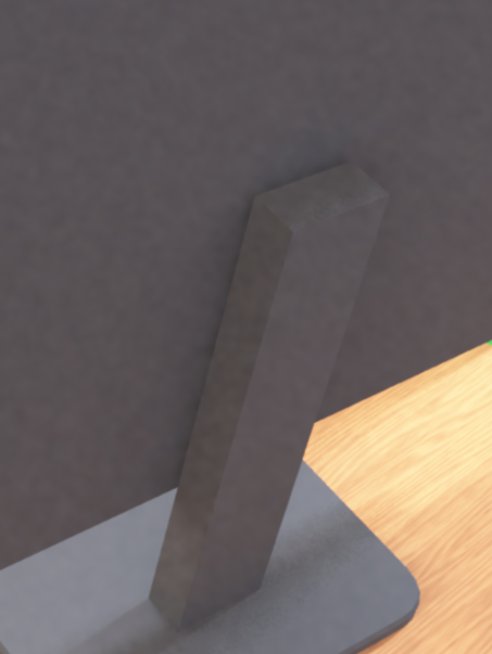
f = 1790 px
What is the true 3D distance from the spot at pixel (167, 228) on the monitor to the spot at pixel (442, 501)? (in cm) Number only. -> 36.8
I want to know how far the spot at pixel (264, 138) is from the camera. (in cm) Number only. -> 71.9
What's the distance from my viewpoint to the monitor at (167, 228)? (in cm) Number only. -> 71.7
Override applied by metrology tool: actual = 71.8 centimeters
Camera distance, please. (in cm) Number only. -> 71.8
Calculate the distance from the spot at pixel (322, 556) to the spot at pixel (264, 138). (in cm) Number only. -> 31.8
